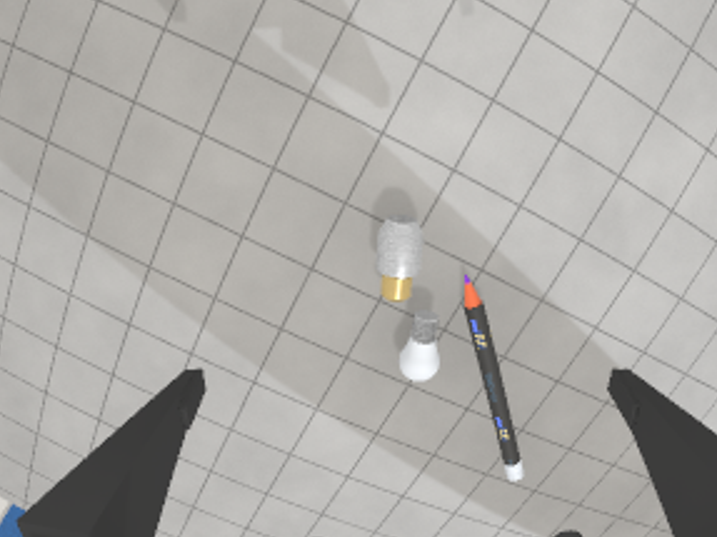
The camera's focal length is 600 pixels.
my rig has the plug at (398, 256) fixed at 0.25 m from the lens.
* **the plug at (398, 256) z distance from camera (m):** 0.25
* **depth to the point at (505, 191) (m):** 0.259
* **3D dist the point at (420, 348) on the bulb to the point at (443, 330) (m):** 0.02
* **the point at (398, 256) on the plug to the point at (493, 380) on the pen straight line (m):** 0.086
